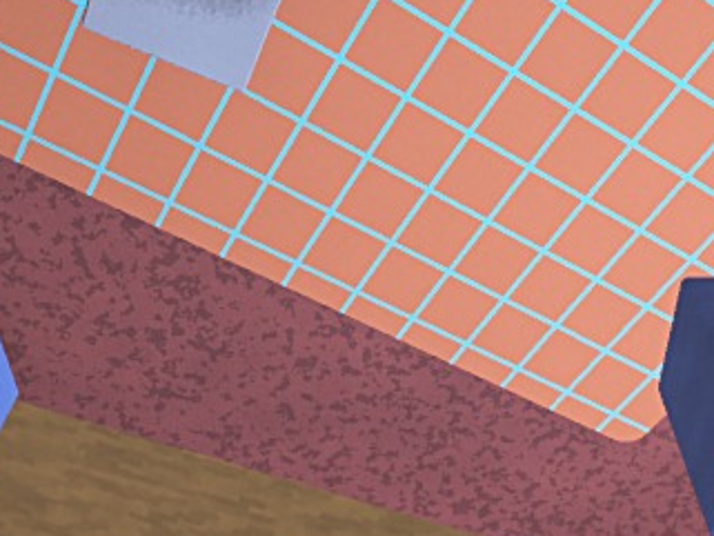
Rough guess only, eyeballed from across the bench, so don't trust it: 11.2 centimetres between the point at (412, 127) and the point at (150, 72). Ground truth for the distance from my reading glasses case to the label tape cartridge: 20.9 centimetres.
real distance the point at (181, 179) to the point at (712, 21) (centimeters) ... 17
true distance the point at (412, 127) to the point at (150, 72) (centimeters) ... 8.1
